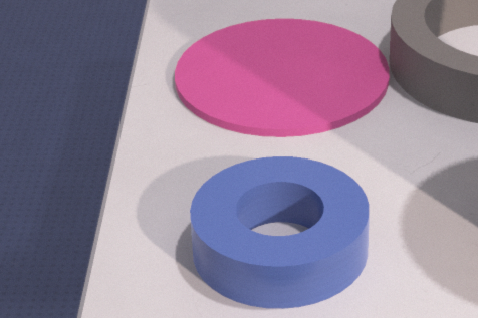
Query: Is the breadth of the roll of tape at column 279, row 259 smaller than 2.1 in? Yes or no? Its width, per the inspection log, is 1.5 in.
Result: yes
